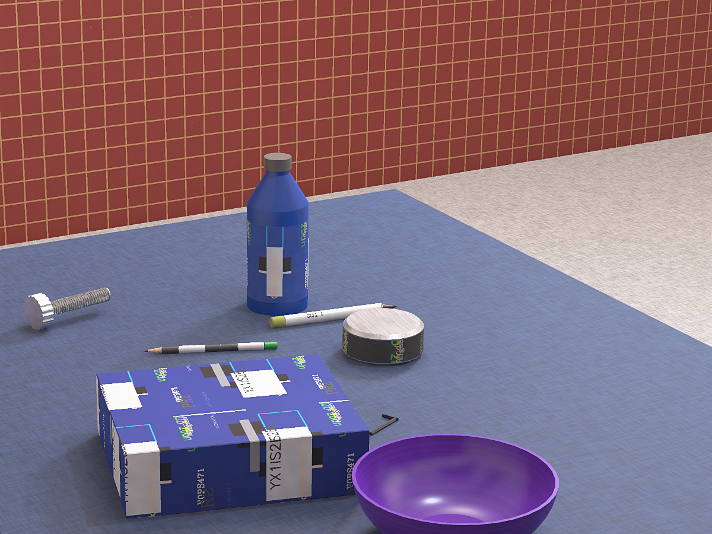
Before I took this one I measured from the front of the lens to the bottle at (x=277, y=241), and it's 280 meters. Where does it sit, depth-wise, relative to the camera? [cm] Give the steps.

280 meters can't be right, so I'll go by the picture.
Actual span ≈ 18.0 cm
Edge pixels: (277, 152), (277, 315)
Apparent span = 315 − 152 = 163 px
Focal length ≈ 1810 px
Distance from the camera = focal length × actual span ÷ apparent span = 1810 × 18.0 ÷ 163 = 199.9 cm
